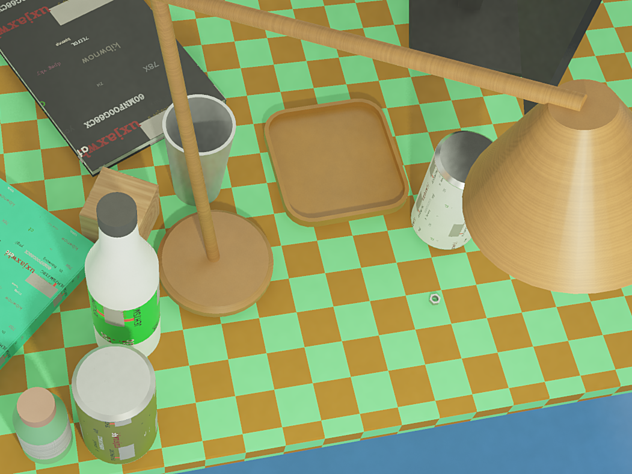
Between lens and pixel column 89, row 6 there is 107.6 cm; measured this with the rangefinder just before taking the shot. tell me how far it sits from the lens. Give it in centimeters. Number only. 107.6
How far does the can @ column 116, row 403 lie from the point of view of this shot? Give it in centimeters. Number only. 78.1
